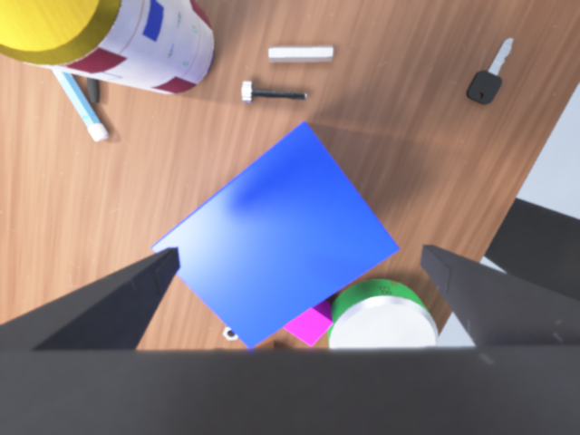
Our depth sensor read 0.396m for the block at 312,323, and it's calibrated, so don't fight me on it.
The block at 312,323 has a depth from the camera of 0.396m.
